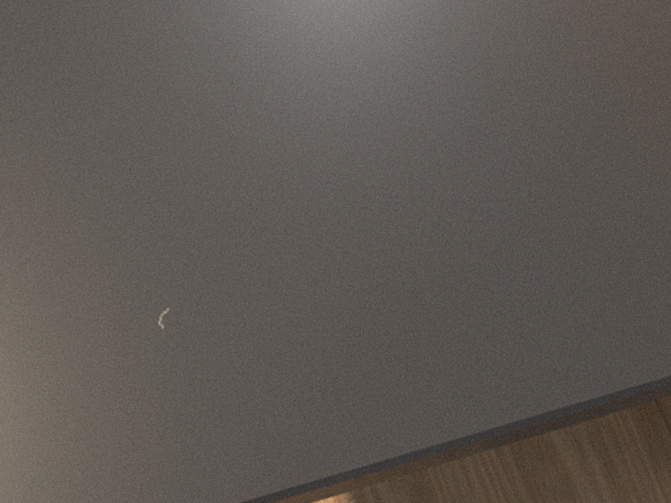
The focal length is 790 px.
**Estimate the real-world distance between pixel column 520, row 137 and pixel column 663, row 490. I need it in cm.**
approx. 72.4cm

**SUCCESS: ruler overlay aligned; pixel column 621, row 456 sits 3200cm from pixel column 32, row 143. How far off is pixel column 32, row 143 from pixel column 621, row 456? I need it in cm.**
Roughly 77.6cm. The 3200cm figure must have the wrong number or unit.

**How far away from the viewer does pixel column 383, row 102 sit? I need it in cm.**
approx. 24.6cm

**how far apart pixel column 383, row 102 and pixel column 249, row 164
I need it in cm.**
approx. 4.6cm

